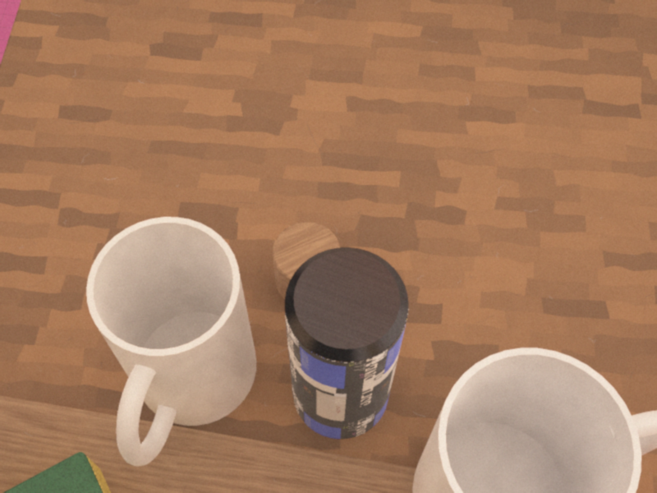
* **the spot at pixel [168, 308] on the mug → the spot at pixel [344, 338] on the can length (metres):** 0.163
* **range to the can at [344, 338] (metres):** 0.354
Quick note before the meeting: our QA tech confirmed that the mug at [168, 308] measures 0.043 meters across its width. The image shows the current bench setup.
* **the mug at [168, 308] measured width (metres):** 0.043
